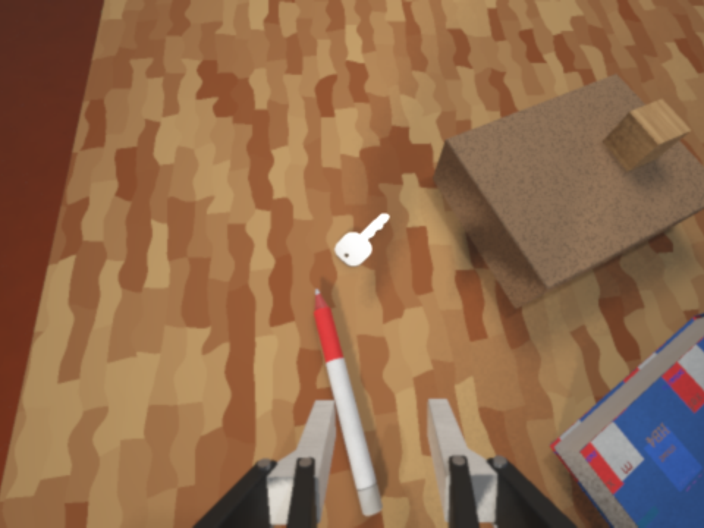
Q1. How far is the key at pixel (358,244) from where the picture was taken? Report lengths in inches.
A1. Approx. 10.6 inches

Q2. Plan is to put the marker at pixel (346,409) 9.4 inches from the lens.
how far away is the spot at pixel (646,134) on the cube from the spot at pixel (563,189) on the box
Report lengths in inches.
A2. Approx. 2.2 inches

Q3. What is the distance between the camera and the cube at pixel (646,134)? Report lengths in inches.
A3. Approx. 8.5 inches

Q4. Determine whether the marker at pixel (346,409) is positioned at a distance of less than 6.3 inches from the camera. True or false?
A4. False

